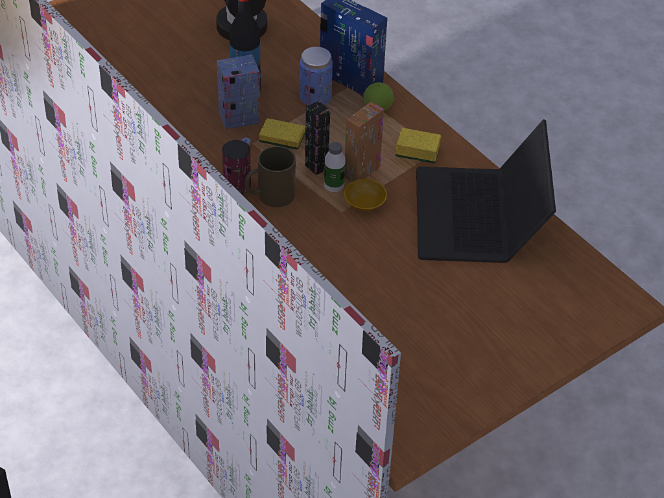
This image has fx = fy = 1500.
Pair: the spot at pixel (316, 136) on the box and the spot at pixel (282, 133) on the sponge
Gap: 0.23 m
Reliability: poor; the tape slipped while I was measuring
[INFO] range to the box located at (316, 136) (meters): 3.52
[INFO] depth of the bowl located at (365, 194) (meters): 3.57
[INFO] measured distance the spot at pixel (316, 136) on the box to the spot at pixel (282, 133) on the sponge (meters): 0.18
